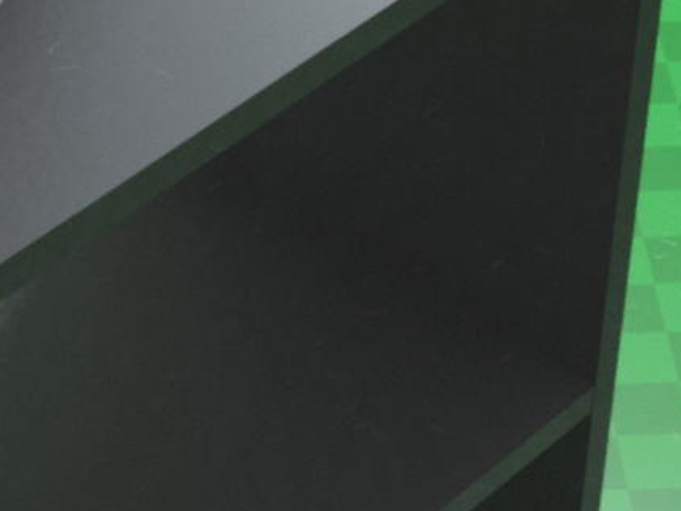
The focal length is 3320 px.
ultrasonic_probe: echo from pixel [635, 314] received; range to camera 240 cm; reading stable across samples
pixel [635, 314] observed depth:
240 cm.
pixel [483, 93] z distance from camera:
141.4 cm.
